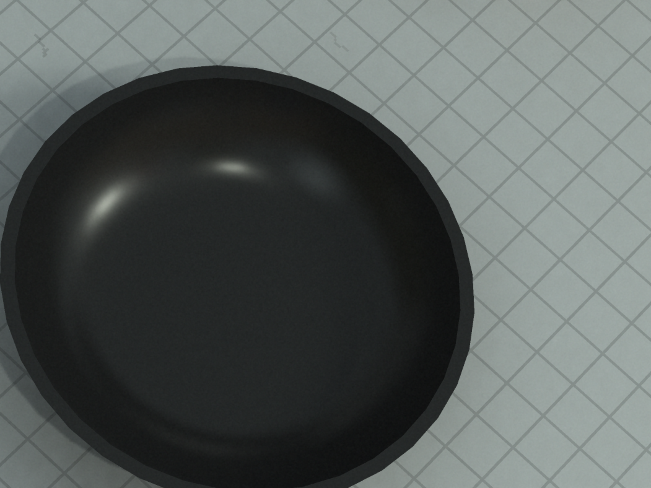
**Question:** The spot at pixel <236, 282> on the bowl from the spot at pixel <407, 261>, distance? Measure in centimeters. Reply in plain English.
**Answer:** The direct distance between the spot at pixel <236, 282> on the bowl and the spot at pixel <407, 261> works out to 4 cm.

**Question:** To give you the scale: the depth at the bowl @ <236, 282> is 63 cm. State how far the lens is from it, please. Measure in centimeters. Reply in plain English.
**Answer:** In camera coordinates, the bowl @ <236, 282> has a depth of 63 cm.

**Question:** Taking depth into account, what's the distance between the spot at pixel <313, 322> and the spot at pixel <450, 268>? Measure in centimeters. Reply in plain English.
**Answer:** A string stretched from the spot at pixel <313, 322> to the spot at pixel <450, 268> would measure 3 cm.

